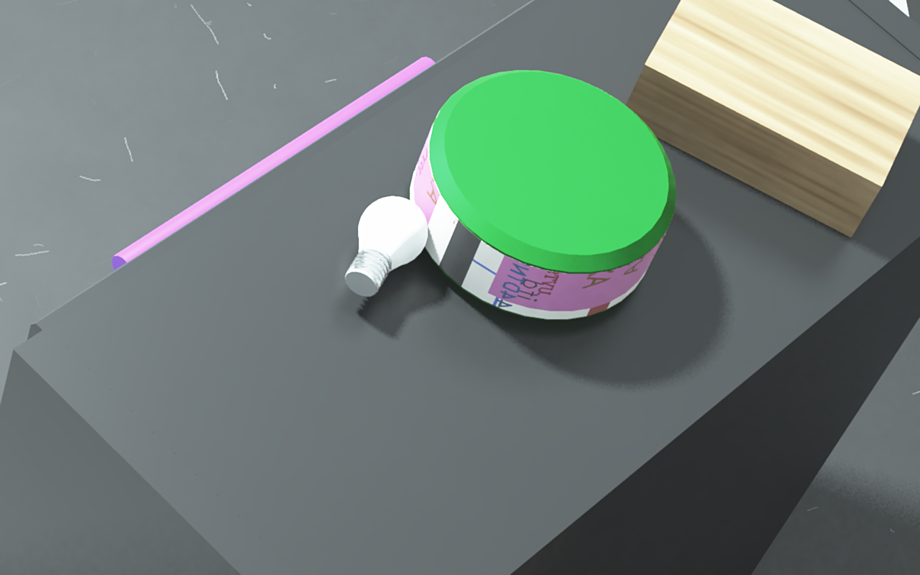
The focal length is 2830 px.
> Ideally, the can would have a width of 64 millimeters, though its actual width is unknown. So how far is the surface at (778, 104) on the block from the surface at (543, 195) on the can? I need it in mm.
Straight-line distance, the surface at (778, 104) on the block to the surface at (543, 195) on the can: 109 millimeters.
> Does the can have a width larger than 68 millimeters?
Yes
